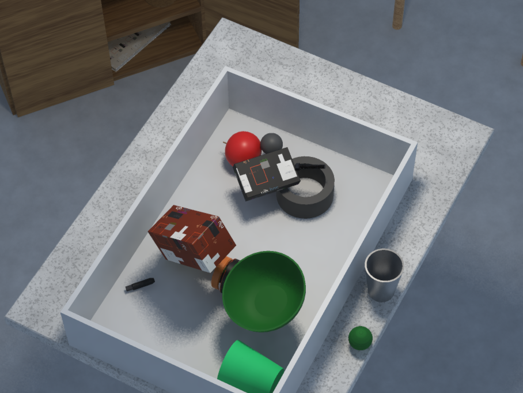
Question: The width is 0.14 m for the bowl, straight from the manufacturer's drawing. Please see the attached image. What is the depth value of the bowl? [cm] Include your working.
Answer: Actual size ≈ 14.0 cm, as given
Opposite edges: (222, 291), (305, 291)
Size in pixels = 305 - 222 = 83 px
Focal length ≈ 1380 px
Distance = focal length × actual size / size in pixels = 1380 × 14.0 / 83 = 232.8 cm
